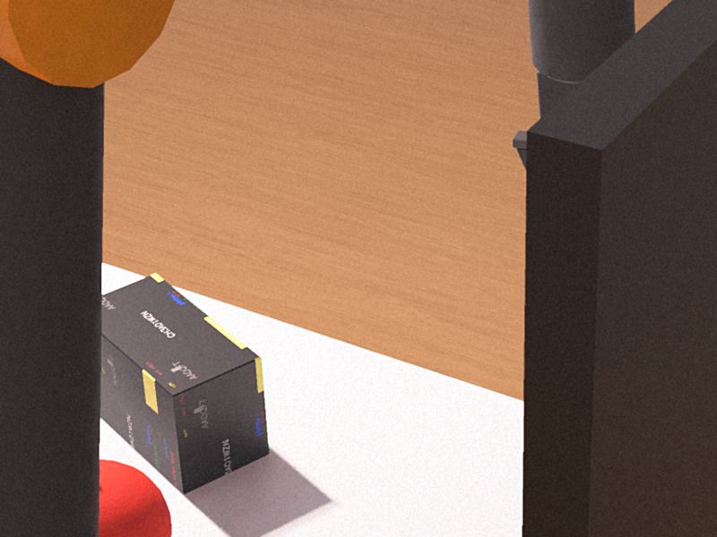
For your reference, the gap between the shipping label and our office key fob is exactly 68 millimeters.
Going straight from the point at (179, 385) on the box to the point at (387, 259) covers 1704 millimeters.
